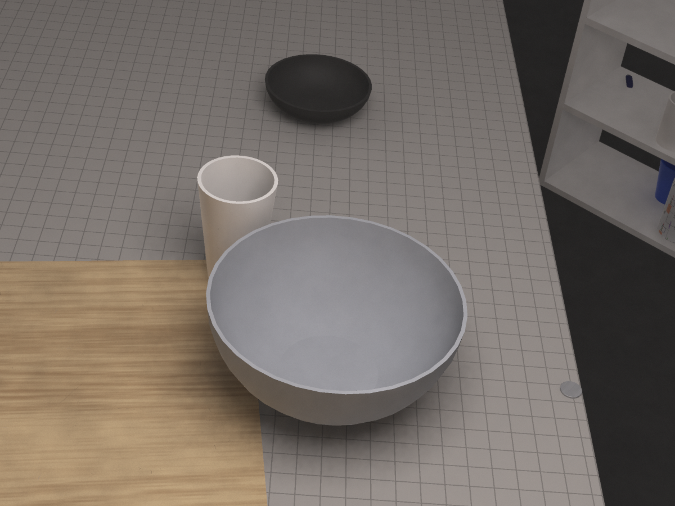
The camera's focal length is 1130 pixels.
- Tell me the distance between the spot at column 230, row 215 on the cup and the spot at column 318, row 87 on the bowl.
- 359mm.
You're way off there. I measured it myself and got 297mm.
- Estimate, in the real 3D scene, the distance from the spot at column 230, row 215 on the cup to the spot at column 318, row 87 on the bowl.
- 297mm.
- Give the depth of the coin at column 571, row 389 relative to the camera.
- 766mm.
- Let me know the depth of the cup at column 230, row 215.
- 759mm.
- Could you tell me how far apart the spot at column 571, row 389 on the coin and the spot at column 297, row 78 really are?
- 407mm.
